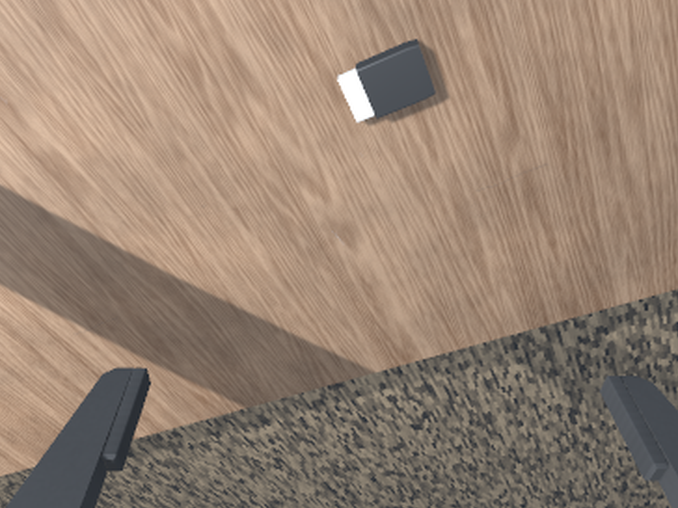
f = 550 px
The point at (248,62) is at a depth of 29.3 cm.
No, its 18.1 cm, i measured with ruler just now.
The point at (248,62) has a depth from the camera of 18.1 cm.
